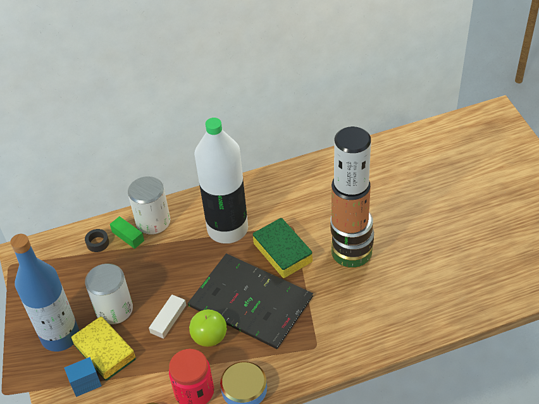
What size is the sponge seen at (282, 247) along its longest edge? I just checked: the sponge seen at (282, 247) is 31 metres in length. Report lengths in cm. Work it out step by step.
31 metres can't be right, so I'll go by the picture.
Distance ≈ 187.7 cm
Edges: (264, 226), (300, 268)
Size in pixels = √((300 − 264)² + (268 − 226)²) = 55 px
Focal length ≈ 910 px
True size = distance × size in pixels ÷ focal length = 187.7 × 55 ÷ 910 = 11.3 cm
